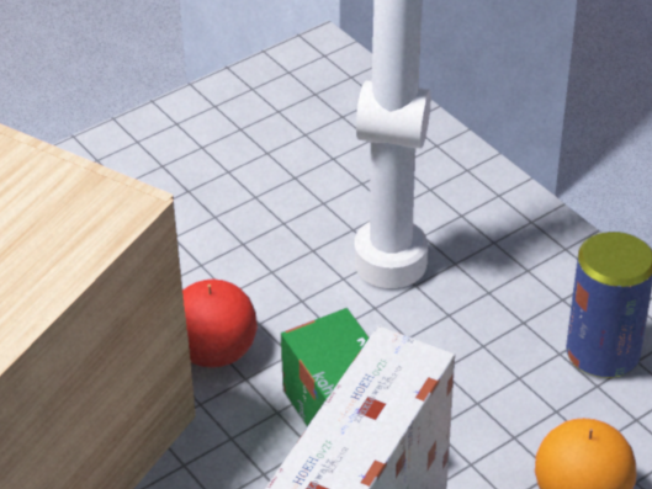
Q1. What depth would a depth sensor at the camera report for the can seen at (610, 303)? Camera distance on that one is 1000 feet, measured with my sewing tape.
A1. About 4.5 feet, going by the photo. Is 1000 feet a typo?

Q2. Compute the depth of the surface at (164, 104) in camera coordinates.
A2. Somewhere near 5.7 feet.

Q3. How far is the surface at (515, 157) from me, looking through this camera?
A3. The depth is 8.8 feet.

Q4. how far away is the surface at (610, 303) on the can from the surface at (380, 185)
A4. About 0.8 feet.

